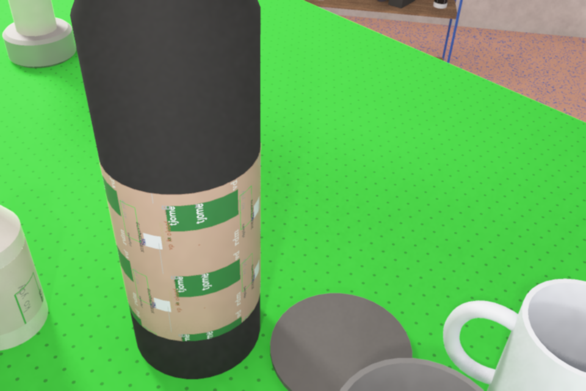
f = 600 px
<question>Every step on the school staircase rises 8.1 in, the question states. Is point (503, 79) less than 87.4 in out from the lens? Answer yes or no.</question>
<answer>No.</answer>
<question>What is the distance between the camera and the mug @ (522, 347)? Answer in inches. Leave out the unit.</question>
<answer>12.7</answer>
